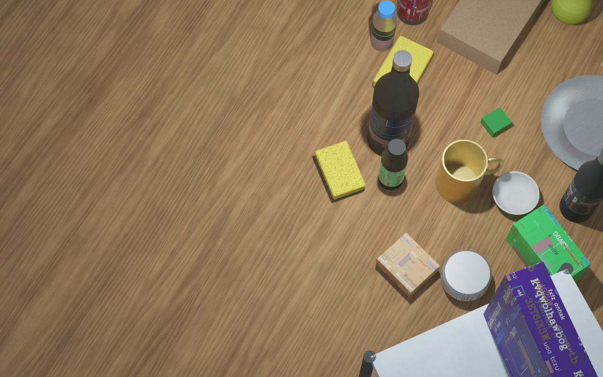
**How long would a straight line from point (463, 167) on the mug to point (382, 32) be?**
My estimate is 0.29 m.

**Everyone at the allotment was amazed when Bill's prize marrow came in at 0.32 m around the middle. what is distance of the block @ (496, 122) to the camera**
It's roughly 2.04 m from the lens.

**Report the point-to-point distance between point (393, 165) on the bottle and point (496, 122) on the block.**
Just about 0.25 m.

